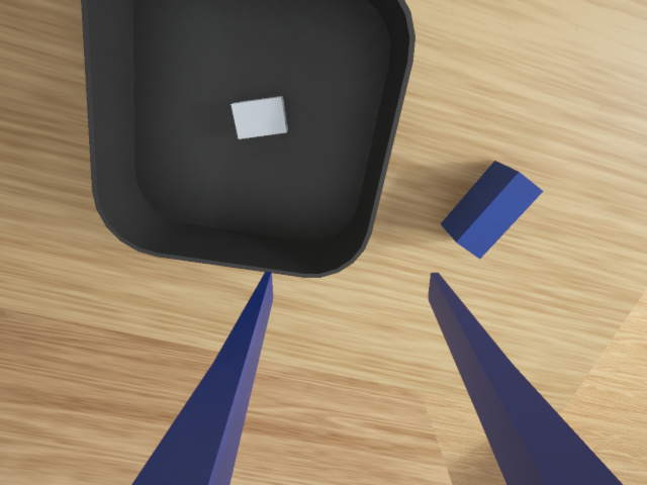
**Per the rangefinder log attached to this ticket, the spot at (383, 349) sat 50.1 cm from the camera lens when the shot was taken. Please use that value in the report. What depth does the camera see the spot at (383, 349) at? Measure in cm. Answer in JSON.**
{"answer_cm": 50.1}

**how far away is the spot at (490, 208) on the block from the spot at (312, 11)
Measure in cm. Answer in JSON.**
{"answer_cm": 24.3}

